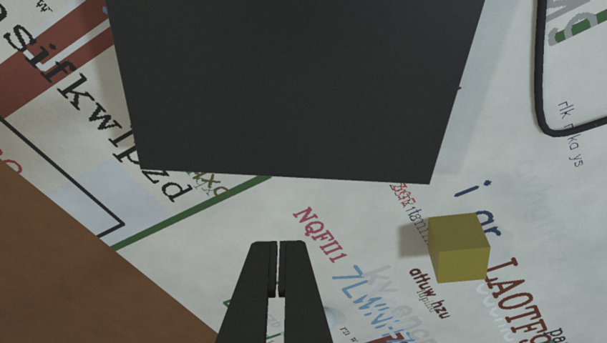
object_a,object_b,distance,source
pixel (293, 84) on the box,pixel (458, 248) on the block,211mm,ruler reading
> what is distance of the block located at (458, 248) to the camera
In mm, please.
Around 385mm
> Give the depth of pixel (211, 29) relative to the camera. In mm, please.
Around 268mm
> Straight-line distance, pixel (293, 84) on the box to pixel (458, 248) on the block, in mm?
211mm
